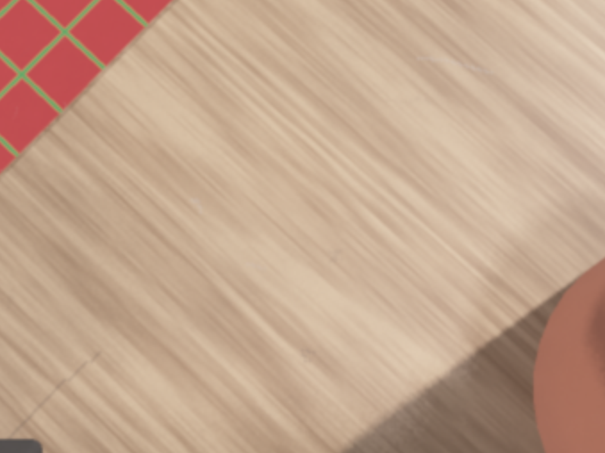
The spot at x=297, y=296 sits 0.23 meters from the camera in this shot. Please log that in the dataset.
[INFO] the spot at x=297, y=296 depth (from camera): 0.23 meters
